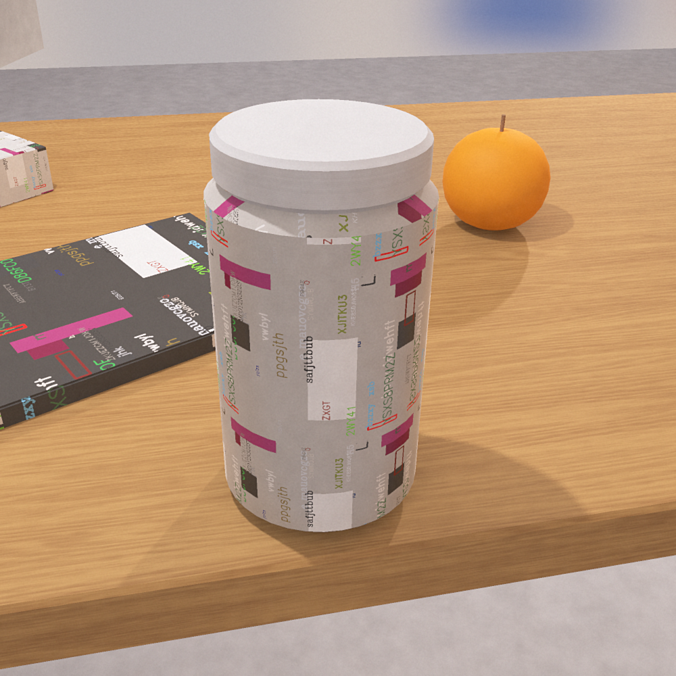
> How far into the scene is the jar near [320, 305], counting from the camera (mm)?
227 millimeters
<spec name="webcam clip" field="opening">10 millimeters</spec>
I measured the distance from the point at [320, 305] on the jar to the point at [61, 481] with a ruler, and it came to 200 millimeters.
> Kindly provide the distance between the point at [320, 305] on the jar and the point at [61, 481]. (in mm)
200 millimeters
